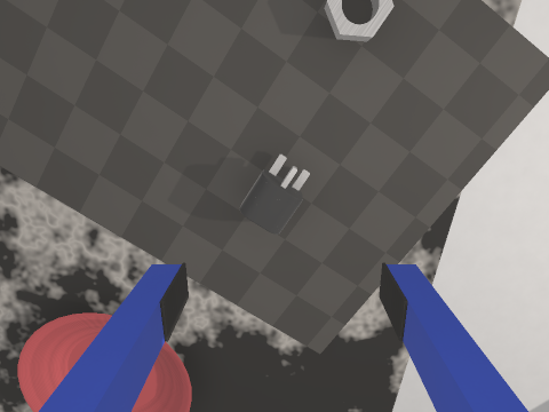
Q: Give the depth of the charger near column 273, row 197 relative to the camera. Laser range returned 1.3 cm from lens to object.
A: Roughly 25.4 cm. The 1.3 cm figure must have the wrong number or unit.
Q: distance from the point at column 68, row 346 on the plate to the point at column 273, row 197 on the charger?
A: 25.6 cm.
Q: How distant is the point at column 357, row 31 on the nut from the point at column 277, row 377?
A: 31.4 cm.
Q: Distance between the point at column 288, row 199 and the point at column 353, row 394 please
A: 22.7 cm.
